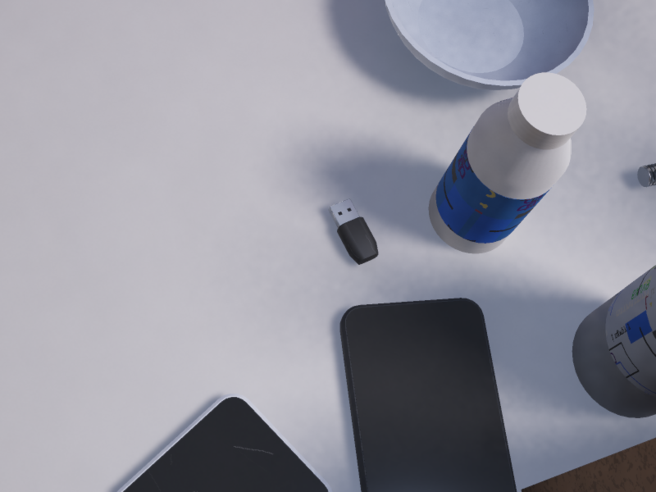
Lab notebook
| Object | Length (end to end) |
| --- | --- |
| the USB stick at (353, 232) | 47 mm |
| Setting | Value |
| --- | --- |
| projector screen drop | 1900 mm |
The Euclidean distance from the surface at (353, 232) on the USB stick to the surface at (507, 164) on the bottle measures 131 mm.
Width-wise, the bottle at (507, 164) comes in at 61 mm.
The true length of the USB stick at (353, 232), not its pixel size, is 47 mm.
